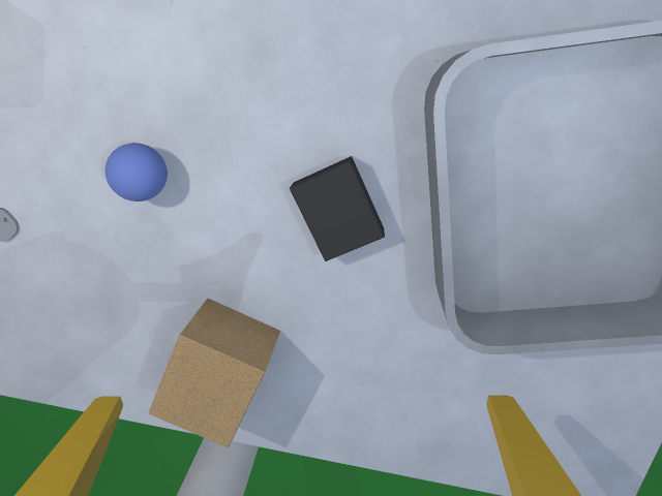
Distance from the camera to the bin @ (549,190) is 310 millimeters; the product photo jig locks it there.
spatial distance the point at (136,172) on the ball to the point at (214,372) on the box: 131 millimeters
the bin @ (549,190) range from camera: 310 millimeters
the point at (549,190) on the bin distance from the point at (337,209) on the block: 134 millimeters
